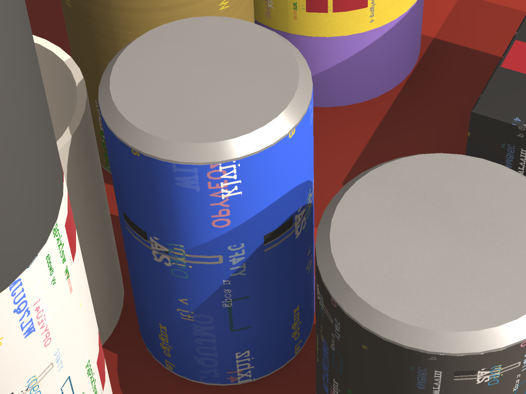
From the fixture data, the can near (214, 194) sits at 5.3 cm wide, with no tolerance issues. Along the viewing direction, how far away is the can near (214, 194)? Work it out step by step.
Physical size = 5.3 cm (your figure)
Edge pixels: (119, 218), (313, 183)
Size in pixels = sqrt((313 - 119)^2 + (218 - 183)^2) = 197 px
Focal length: about 1240 px
Distance from the camera = focal length * physical size / size in pixels = 1240 * 5.3 / 197 = 33.4 cm
